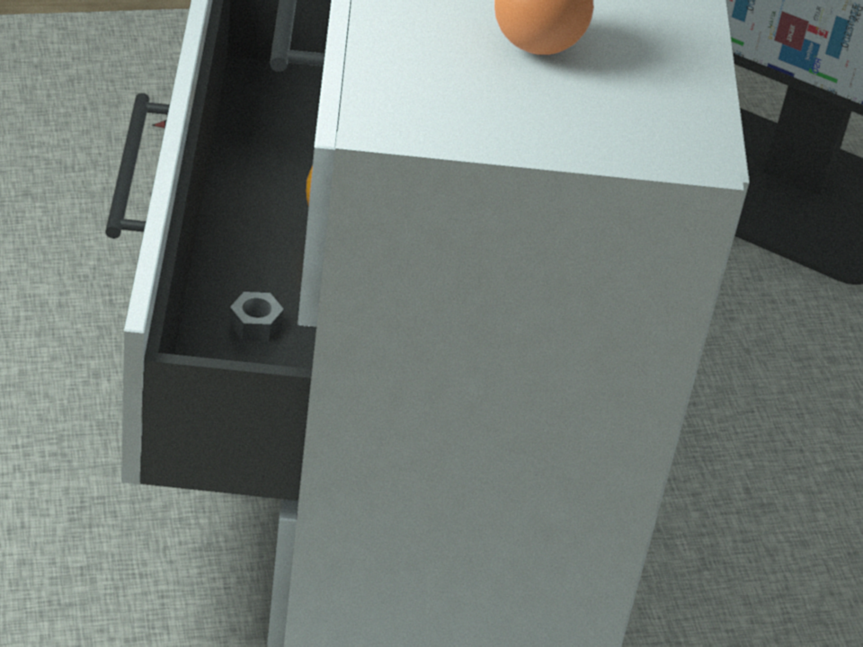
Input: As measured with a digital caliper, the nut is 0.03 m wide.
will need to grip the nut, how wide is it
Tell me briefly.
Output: 0.03 m wide.
